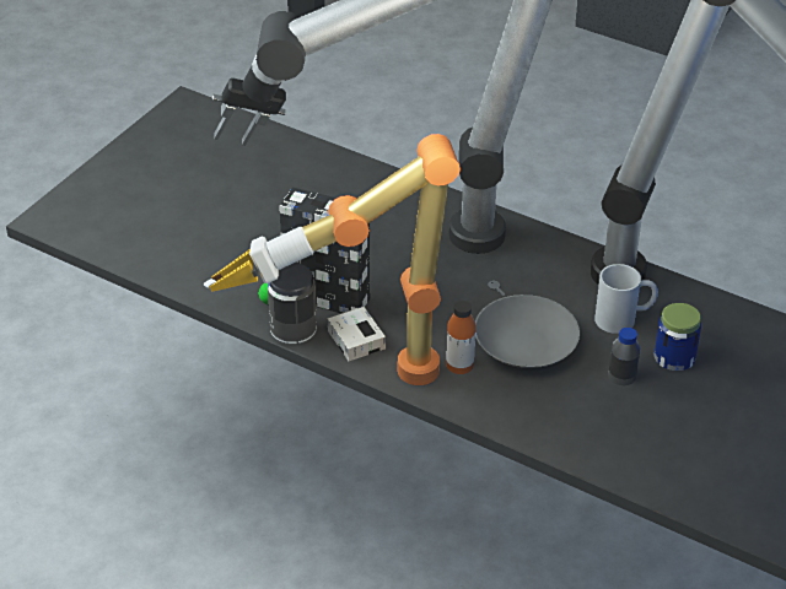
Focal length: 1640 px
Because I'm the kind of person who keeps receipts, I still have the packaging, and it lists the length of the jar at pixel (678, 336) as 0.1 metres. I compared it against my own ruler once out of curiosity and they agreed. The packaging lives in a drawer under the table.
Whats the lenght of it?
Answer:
0.1 metres.
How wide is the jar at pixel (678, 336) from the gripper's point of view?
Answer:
Roughly 0.06 metres.
